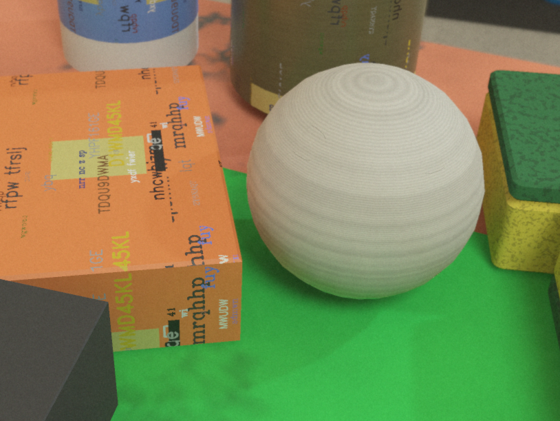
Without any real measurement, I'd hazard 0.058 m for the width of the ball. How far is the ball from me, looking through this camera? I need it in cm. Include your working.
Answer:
Real size ~ 5.4 cm
Edge pixels: (269, 113), (462, 249)
Size in pixels = sqrt((462 - 269)**2 + (249 - 113)**2) = 236 px
Focal length ~ 890 px
Depth = focal length * real size / size in pixels = 890 * 5.4 / 236 = 20.4 cm
